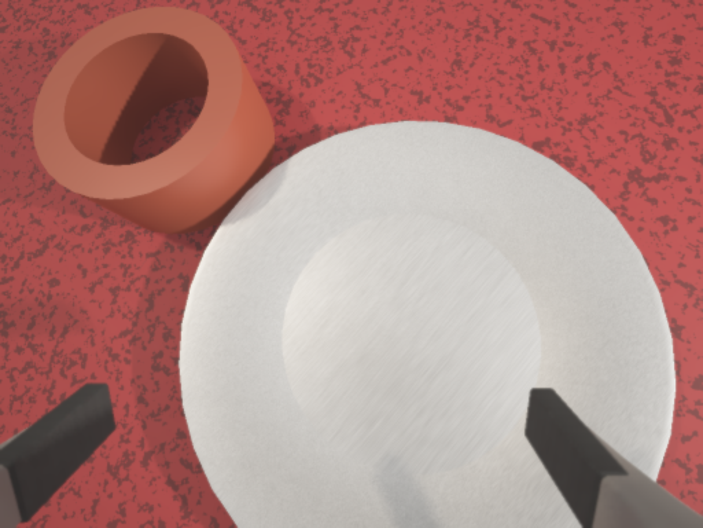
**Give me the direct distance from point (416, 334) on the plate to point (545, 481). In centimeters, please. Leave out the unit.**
7.8

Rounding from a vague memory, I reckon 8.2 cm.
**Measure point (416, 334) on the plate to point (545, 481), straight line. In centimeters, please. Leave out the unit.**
7.8

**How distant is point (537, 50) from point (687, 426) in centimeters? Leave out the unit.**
20.6

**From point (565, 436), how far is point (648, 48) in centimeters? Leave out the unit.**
24.1

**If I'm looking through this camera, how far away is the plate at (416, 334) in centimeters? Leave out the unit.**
17.8

